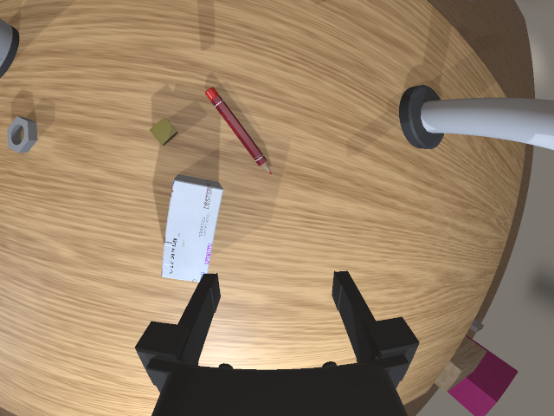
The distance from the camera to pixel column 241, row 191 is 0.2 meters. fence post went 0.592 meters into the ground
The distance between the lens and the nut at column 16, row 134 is 0.116 meters.
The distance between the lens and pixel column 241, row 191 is 0.2 meters.
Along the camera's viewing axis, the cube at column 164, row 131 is 0.156 meters out.
